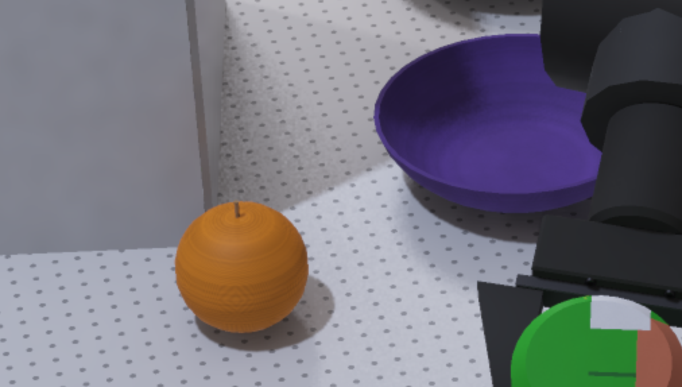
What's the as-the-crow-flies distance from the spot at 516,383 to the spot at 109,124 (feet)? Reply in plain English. Somewhere around 1.8 feet.
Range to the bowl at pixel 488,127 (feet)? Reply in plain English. Its depth is about 6.1 feet.
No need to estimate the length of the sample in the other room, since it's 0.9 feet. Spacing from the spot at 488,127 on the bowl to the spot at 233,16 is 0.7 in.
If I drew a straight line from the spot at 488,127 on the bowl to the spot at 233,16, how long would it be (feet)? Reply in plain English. I think there's been a mix-up: it looks like 0.7 feet, not 0.7 in.
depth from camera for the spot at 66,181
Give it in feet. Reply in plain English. 5.7 feet, roughly.
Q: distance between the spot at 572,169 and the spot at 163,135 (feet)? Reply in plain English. ~0.8 feet
